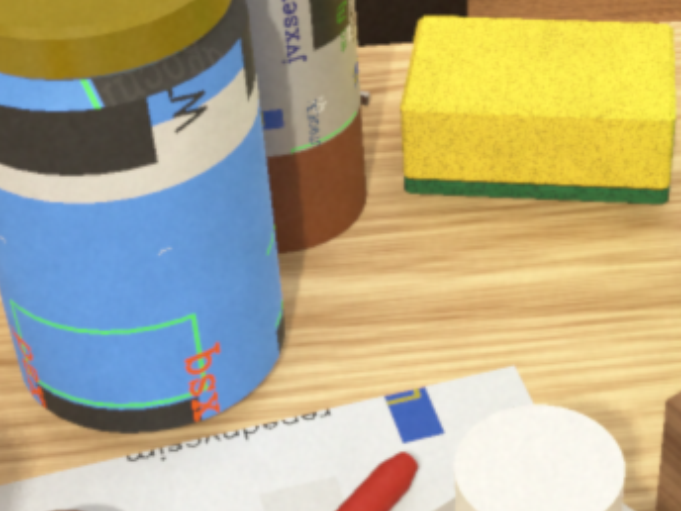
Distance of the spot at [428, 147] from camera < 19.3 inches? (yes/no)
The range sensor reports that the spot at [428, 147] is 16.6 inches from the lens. yes
